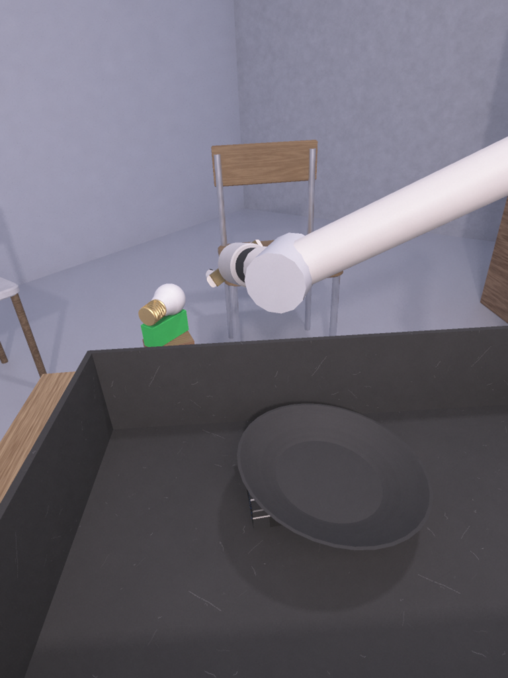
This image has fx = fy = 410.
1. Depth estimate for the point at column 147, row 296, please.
About 247.2 cm
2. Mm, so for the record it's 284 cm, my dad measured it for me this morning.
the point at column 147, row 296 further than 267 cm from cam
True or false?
True
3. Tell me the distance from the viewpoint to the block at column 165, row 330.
About 62.6 cm
